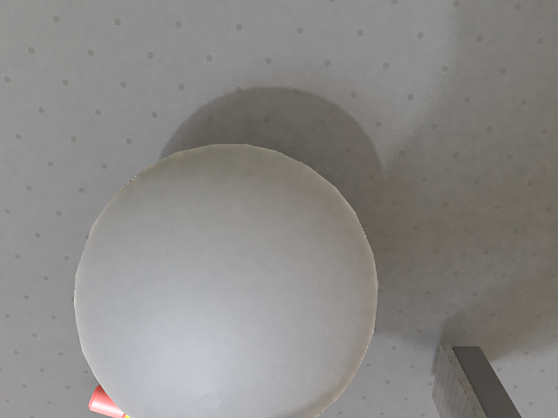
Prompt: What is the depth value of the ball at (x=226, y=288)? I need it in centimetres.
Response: 5.9 cm

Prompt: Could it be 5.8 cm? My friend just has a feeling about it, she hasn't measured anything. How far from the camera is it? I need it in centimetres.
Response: 5.9 cm

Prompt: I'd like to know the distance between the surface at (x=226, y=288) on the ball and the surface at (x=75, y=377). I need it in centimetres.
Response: 10.1 cm

